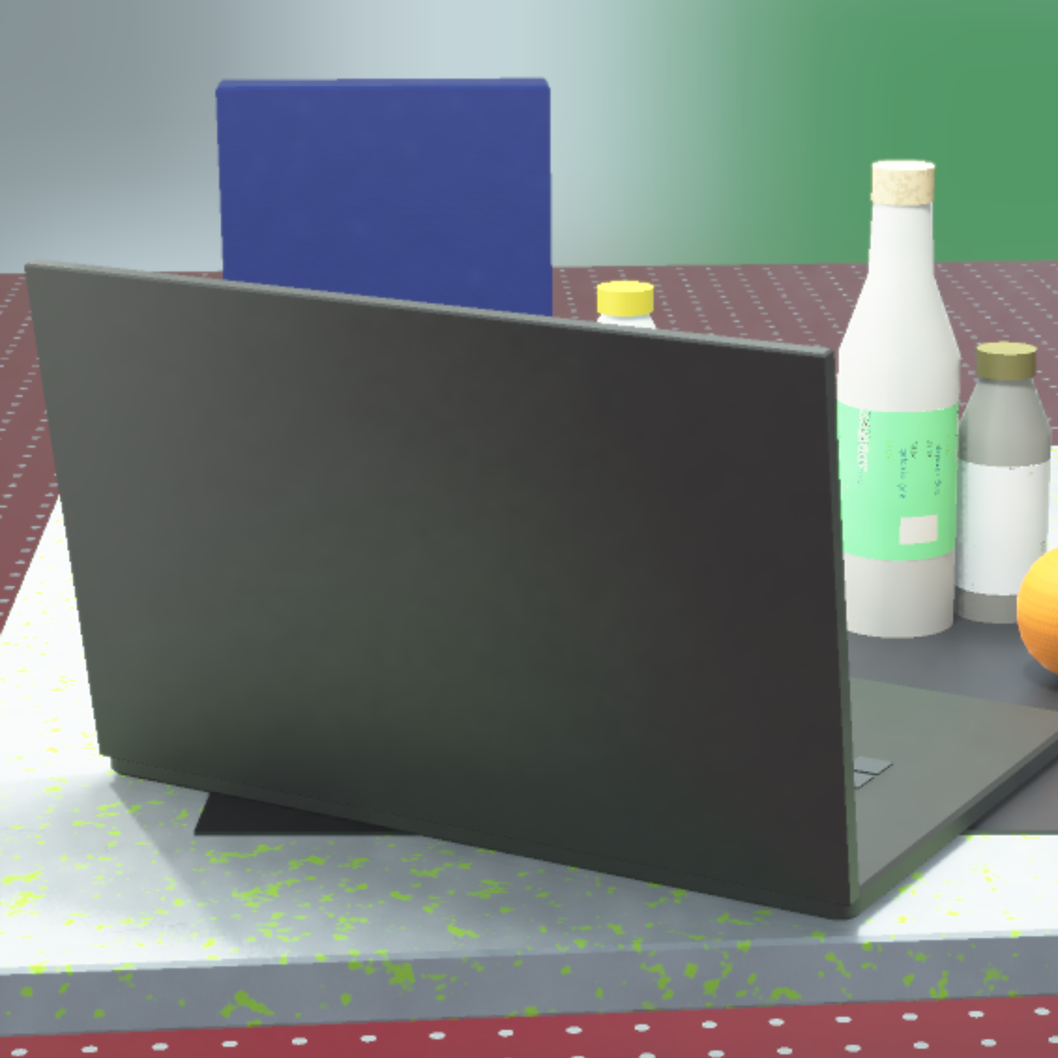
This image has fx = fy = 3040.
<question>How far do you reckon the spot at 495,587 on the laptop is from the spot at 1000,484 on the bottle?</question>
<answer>41 cm</answer>
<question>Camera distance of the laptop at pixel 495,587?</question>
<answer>117.4 cm</answer>
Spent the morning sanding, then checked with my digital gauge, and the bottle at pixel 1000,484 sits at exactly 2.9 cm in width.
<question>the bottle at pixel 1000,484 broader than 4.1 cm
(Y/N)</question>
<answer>N</answer>
